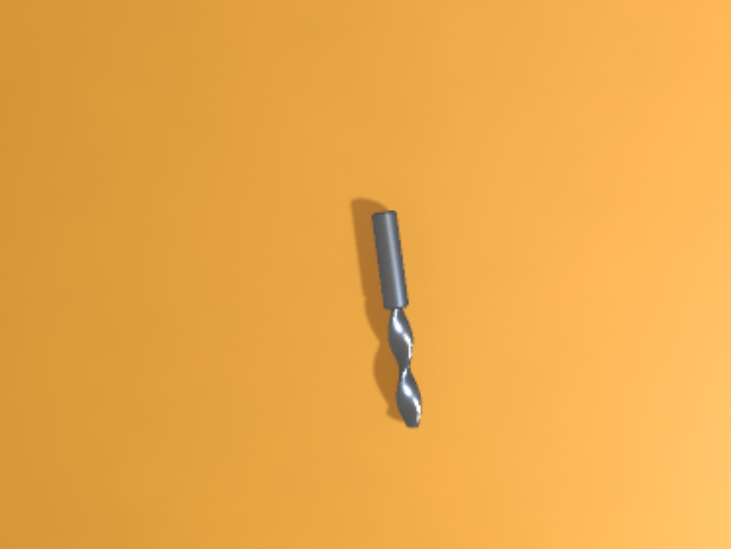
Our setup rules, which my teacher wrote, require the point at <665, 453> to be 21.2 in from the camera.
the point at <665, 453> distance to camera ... 18 in
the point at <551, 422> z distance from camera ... 18.1 in
